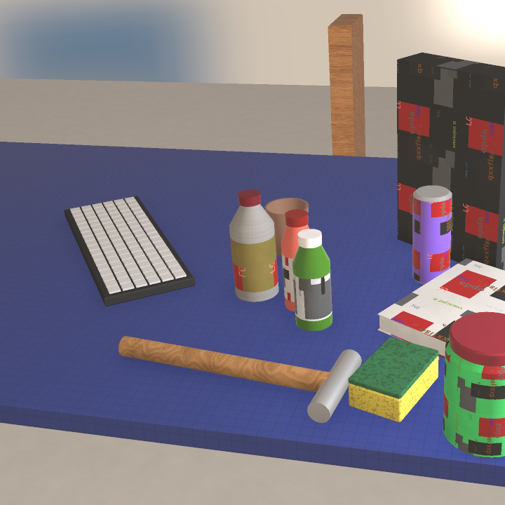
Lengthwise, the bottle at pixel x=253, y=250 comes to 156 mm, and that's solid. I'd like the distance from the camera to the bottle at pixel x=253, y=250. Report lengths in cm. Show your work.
True span ≈ 15.6 cm (given)
Opposite edges: (248, 189), (257, 301)
Span in pixels = √((257 − 248)² + (301 − 189)²) = 112 px
Focal length ≈ 840 px
Distance from the camera = focal length × true span ÷ span in pixels = 840 × 15.6 ÷ 112 = 117.0 cm
